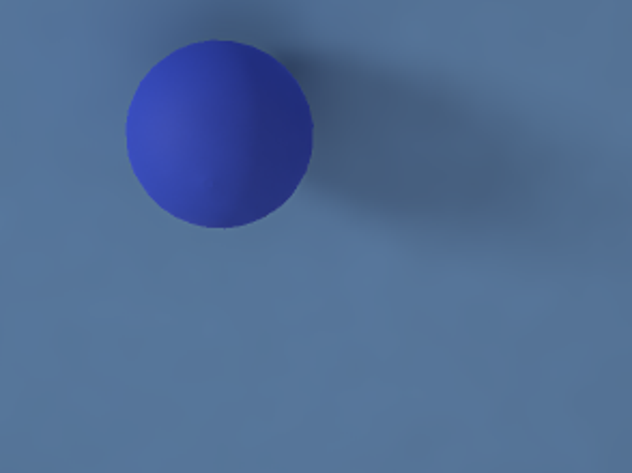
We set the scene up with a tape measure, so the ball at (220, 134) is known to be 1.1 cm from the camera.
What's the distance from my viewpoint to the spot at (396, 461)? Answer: Approx. 34.9 cm
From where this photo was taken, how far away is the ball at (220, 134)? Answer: 1.1 cm can't be right. It looks like about 24.2 cm.
